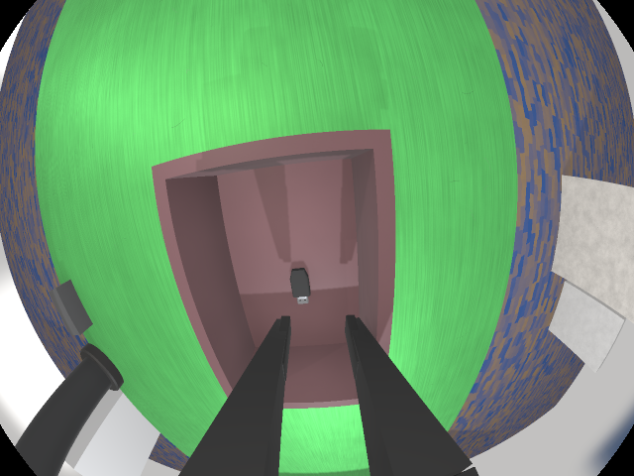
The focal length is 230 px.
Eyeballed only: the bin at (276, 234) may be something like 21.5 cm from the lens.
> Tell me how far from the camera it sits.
Approximately 15.4 cm.
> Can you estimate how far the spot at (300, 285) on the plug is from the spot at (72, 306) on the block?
31.4 cm
